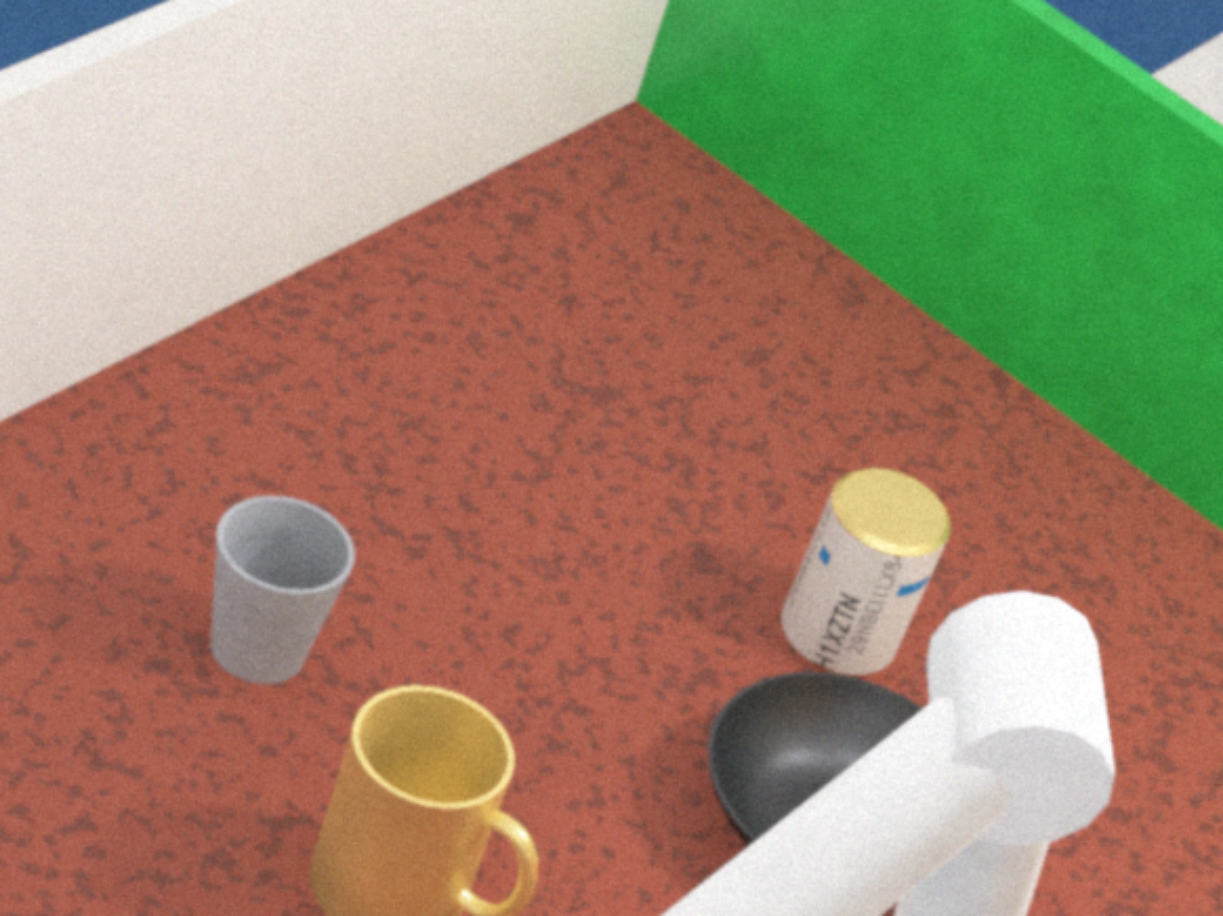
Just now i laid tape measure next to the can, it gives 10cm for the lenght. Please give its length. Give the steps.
Actual size ≈ 10.0 cm (your figure)
So the length is 10.0 cm.
